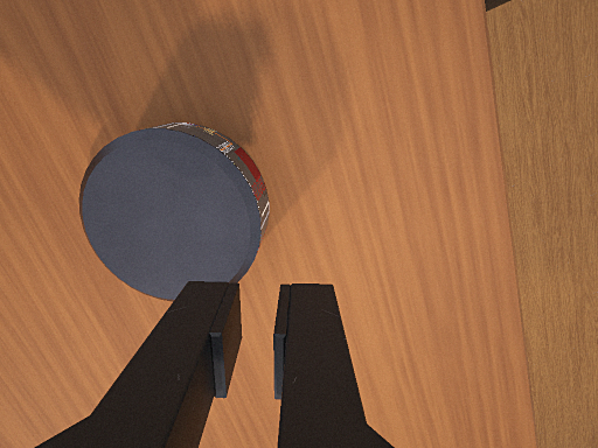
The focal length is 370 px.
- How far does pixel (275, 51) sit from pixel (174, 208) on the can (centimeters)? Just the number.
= 8.5
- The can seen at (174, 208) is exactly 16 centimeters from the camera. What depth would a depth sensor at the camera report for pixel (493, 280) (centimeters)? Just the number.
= 20
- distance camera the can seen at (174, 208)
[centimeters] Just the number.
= 16
